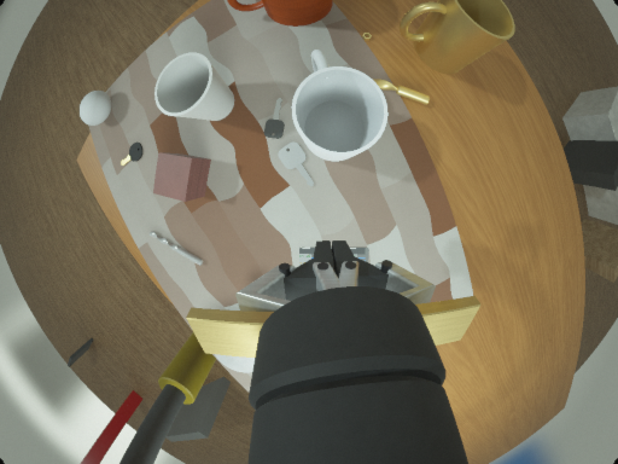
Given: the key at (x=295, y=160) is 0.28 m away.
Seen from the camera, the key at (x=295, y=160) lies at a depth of 0.28 m.
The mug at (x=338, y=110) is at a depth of 0.26 m.
